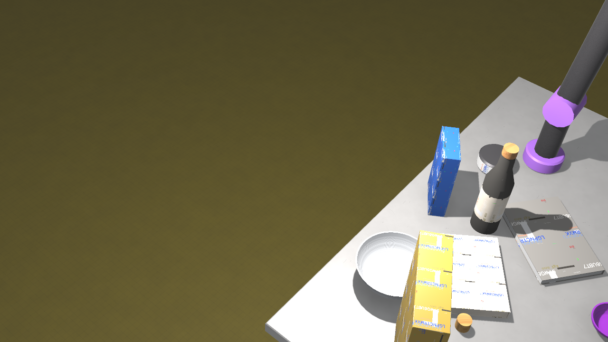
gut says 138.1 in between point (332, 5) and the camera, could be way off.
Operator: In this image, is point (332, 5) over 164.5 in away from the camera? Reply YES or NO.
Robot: NO
